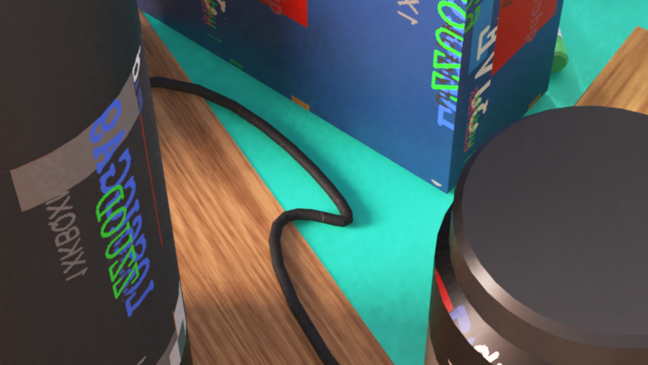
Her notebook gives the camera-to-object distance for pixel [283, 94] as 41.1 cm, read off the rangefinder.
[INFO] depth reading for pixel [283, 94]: 41.1 cm
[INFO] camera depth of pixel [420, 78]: 36 cm
